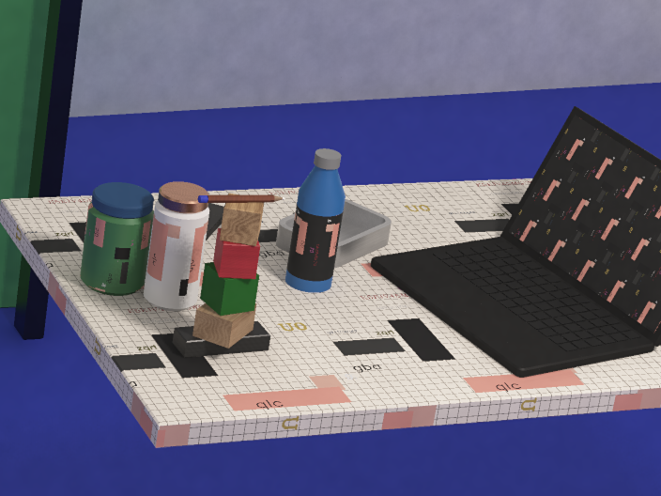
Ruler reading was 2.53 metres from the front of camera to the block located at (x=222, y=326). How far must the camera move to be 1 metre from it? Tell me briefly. That comes to 1.53 metres.
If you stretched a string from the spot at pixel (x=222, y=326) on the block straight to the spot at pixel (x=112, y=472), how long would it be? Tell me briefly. I get 1.23 metres.
